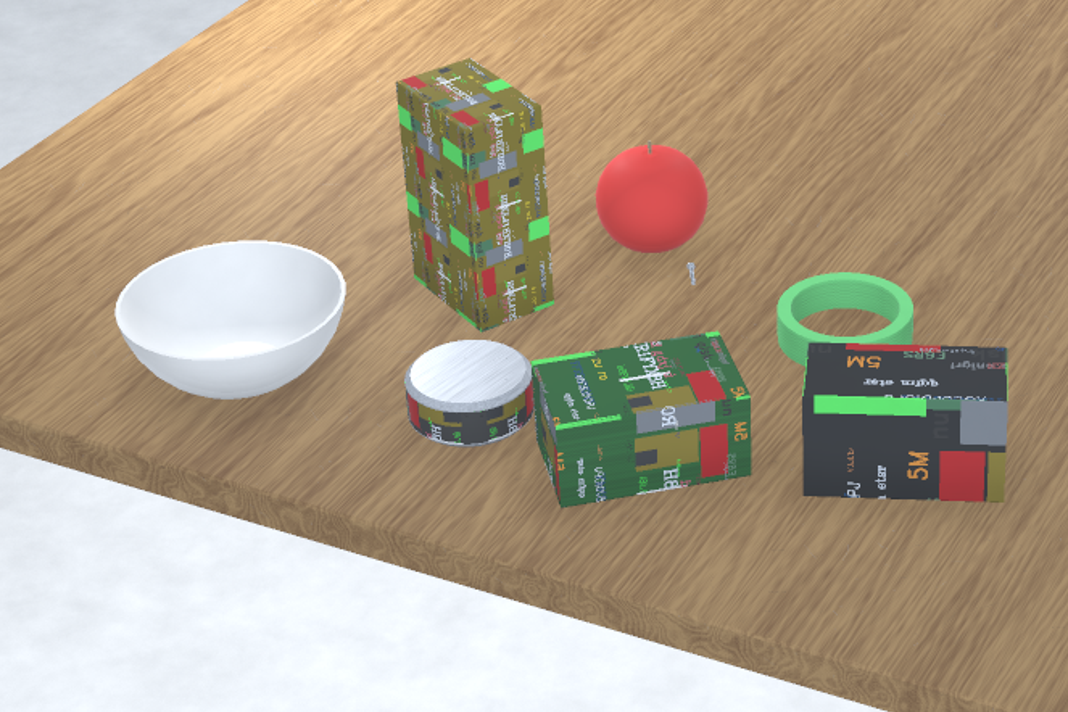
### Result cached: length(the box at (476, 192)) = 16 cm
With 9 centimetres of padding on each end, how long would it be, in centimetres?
34

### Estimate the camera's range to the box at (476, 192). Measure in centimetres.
153

